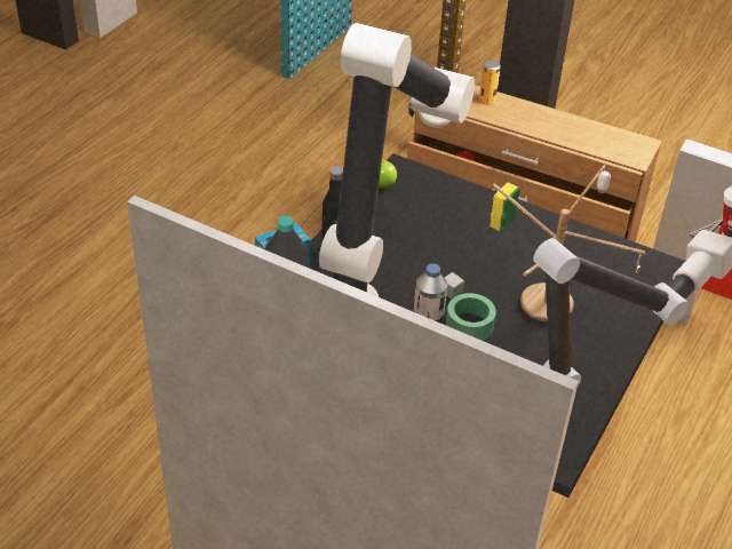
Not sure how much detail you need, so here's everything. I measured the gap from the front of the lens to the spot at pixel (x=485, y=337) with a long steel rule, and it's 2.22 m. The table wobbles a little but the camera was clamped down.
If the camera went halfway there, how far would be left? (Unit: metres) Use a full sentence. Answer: Going by the figure you gave, it's 1.11 m.
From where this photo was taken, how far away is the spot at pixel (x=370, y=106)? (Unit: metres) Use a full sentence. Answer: The scene depth at the spot at pixel (x=370, y=106) is 1.98 m.
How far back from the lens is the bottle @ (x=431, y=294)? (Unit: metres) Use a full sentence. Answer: Along the camera's viewing axis, the bottle @ (x=431, y=294) is 2.19 m out.
